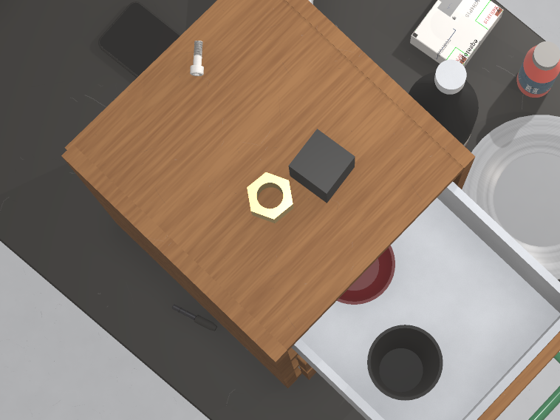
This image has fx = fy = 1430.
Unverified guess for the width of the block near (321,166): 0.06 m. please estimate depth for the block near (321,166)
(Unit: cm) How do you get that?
True span ~ 4.7 cm
Endpoints: (301, 150), (343, 181)
Span in pixels = sqrt((343 - 301)**2 + (181 - 150)**2) = 52 px
Distance = focal length * true span / span in pixels = 1430 * 4.7 / 52 = 129.2 cm
